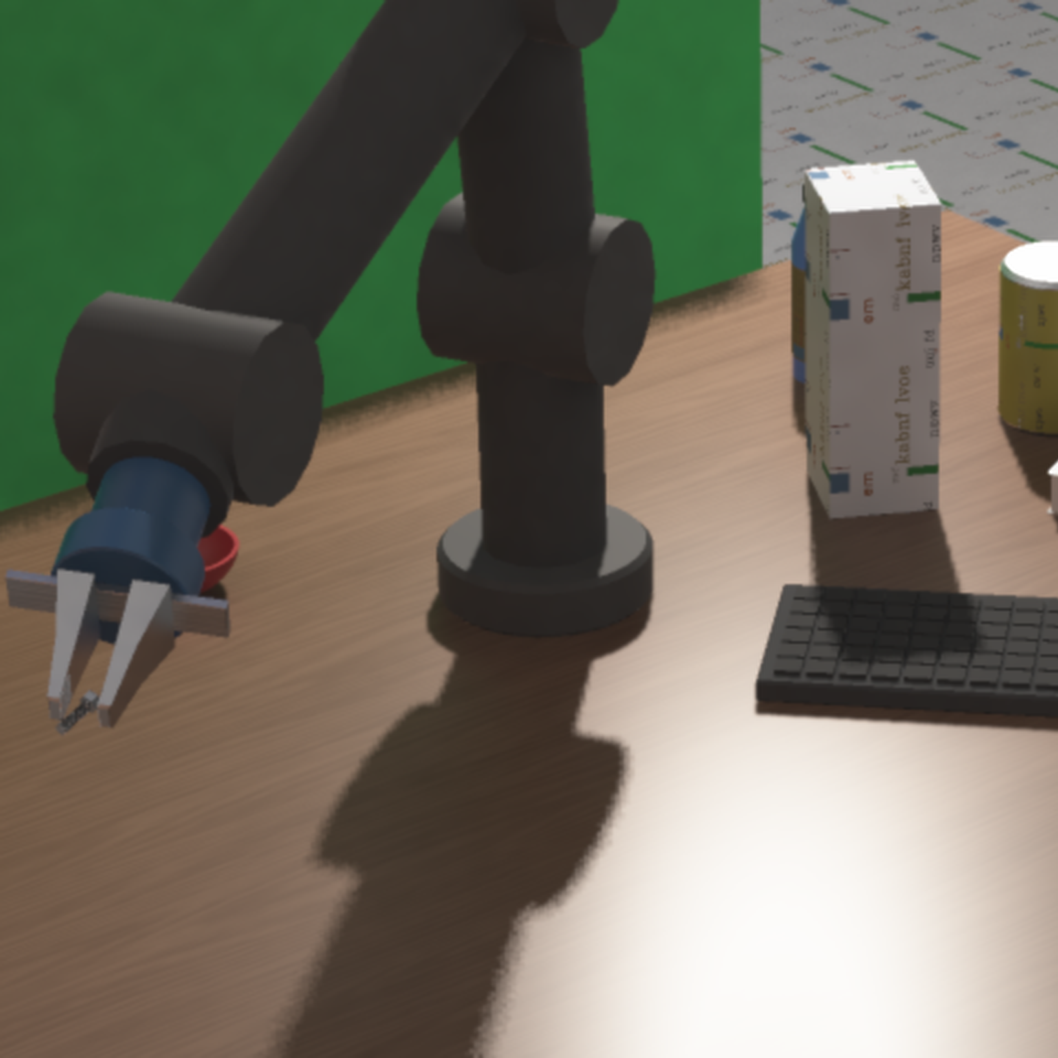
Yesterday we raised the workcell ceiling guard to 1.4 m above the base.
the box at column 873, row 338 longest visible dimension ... 0.22 m
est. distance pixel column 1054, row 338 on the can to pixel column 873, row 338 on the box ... 0.17 m
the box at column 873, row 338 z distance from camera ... 2.88 m
